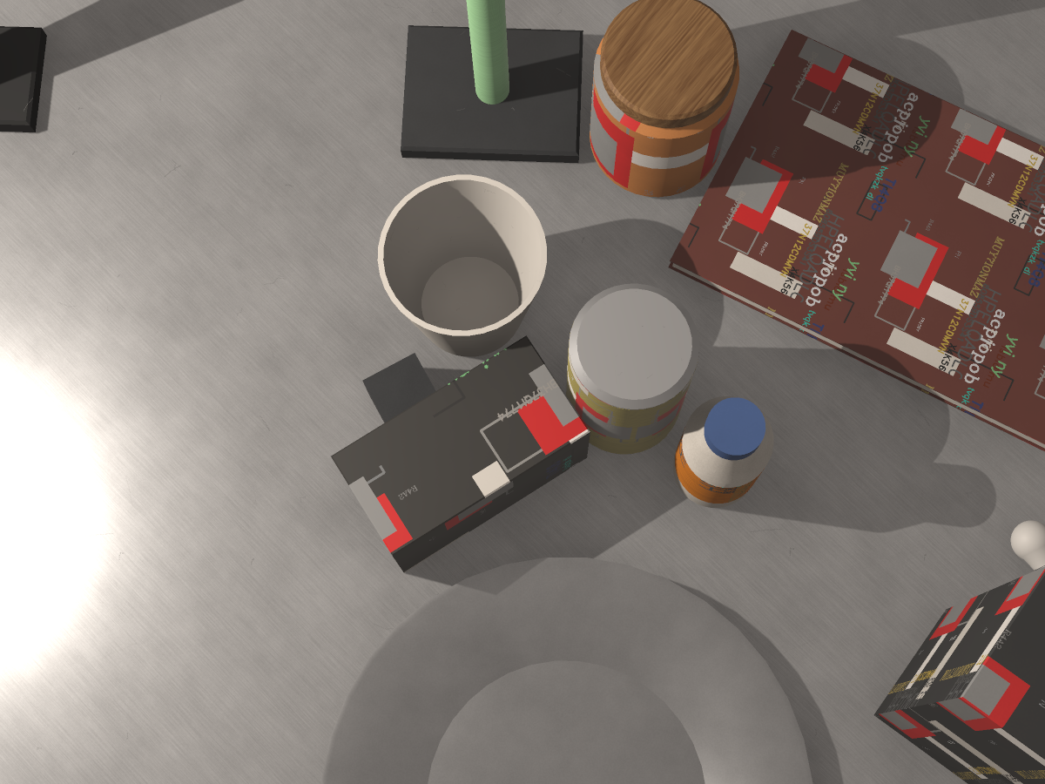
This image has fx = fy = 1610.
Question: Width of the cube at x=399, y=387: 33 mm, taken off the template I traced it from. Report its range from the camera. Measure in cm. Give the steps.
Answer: Physical size: about 3.3 cm (given)
Endpoints: (372, 402), (425, 373)
Apparent size = sqrt((425 - 372)^2 + (402 - 373)^2) = 60 px
Depth = focal length * physical size / apparent size = 1610 * 3.3 / 60 = 88.5 cm
